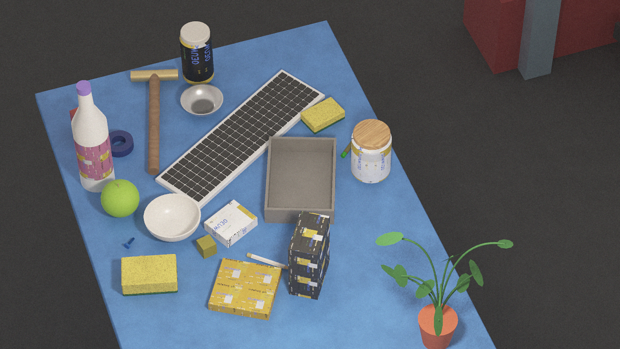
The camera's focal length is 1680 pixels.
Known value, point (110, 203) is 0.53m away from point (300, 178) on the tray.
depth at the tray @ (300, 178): 4.64m
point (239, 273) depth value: 4.4m
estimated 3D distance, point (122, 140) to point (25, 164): 1.35m
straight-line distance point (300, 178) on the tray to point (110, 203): 0.53m
